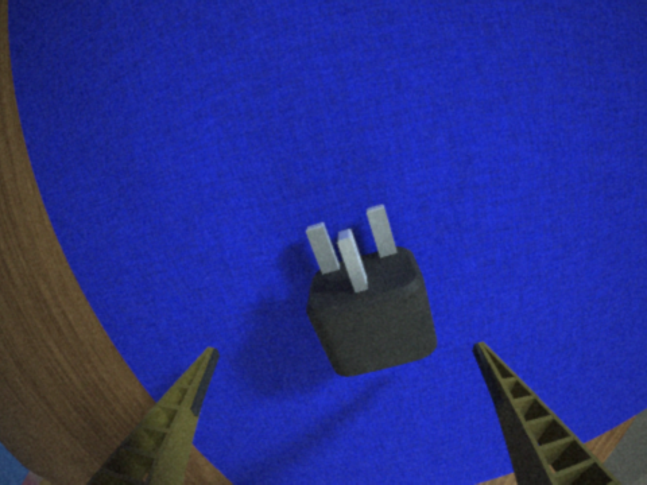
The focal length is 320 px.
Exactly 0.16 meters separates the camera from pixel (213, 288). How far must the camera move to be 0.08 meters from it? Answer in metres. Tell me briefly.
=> That comes to 0.08 meters.
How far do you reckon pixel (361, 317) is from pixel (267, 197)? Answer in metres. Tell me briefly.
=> 0.066 meters
